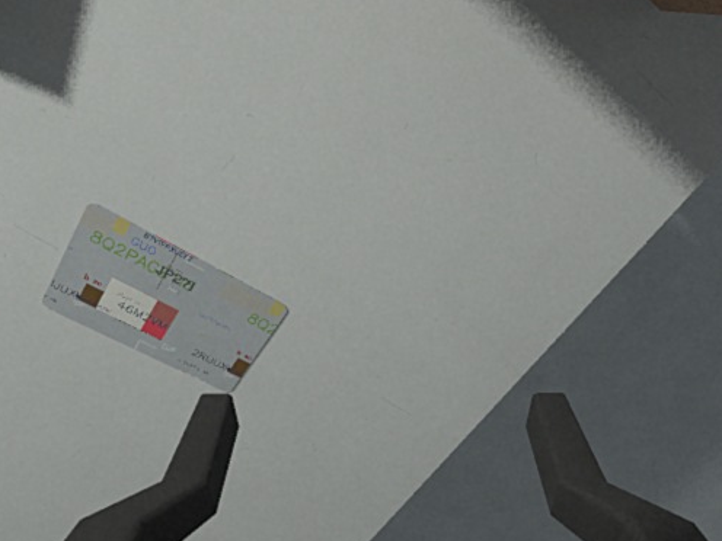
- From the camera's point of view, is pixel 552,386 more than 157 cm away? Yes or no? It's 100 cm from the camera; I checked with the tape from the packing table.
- No
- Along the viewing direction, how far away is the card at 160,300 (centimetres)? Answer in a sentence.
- It's 22 cm away.
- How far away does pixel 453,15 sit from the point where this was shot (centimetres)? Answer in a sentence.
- The camera is 17 cm from pixel 453,15.
